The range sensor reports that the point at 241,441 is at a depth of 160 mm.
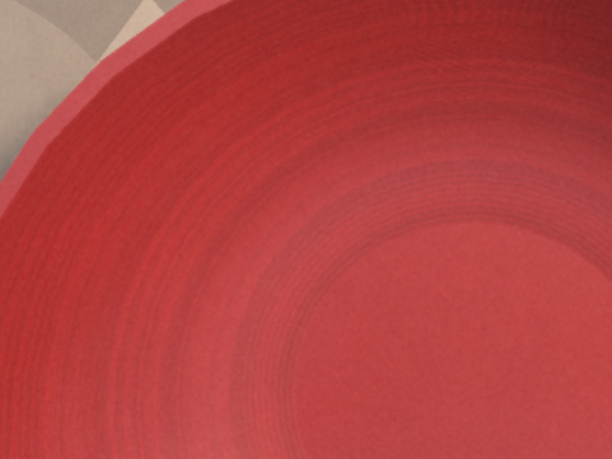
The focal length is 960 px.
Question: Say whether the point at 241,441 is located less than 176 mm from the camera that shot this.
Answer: yes

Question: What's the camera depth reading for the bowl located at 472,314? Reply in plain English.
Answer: 152 mm.

